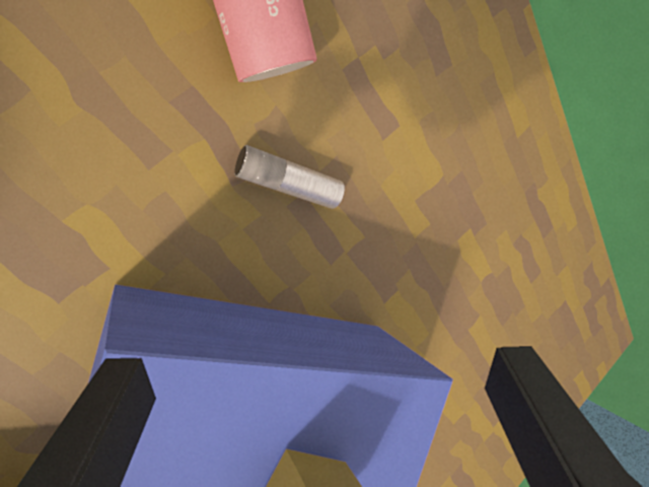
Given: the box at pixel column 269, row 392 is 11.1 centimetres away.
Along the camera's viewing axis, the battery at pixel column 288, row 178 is 14.3 centimetres out.
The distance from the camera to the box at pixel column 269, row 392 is 11.1 centimetres.
